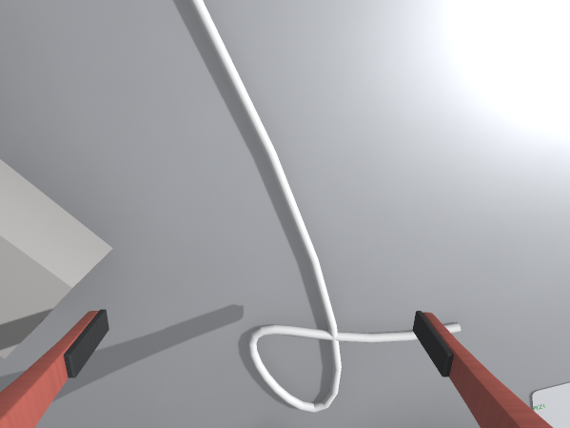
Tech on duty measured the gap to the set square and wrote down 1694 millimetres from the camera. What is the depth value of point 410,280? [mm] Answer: 167
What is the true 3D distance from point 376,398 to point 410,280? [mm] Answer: 75
